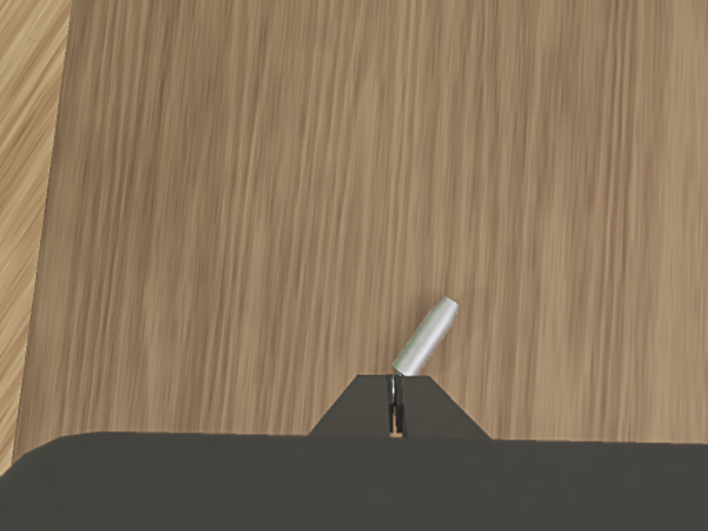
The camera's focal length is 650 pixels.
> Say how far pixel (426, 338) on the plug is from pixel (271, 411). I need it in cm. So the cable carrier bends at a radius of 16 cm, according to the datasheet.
7 cm
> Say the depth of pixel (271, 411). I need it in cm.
25 cm
